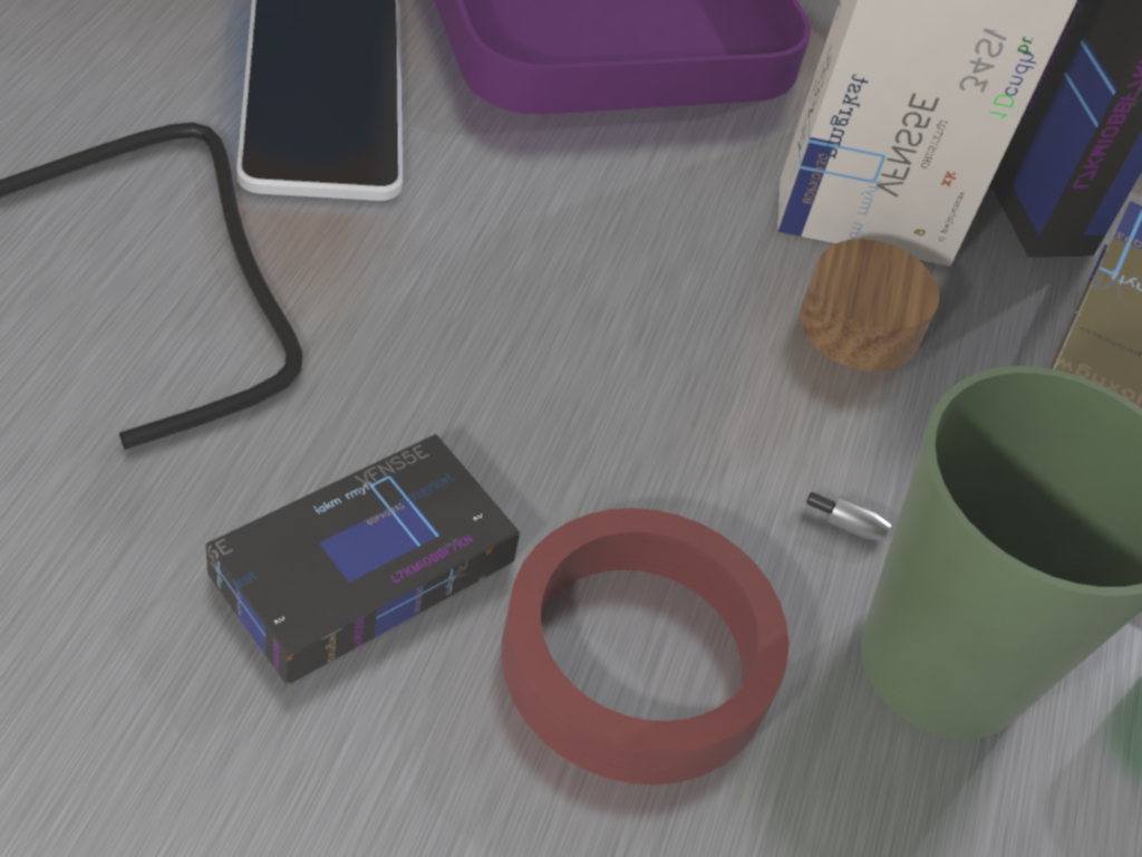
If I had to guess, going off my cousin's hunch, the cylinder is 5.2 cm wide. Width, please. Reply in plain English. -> The true width of the cylinder is 5.3 cm.
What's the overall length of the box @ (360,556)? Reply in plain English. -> Along its longest axis, the box @ (360,556) measures 9.8 cm.
